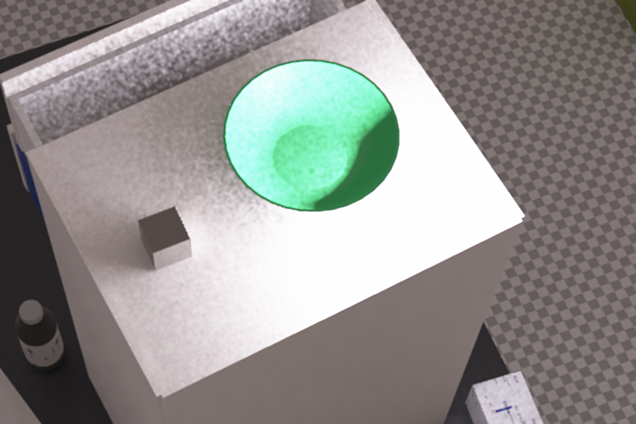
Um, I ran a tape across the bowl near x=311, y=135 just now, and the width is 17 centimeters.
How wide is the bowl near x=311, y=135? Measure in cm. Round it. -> 17
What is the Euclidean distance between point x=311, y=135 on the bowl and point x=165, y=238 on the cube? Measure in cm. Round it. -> 20
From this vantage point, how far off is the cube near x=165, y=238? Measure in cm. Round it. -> 131
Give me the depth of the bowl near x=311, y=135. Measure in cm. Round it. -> 140
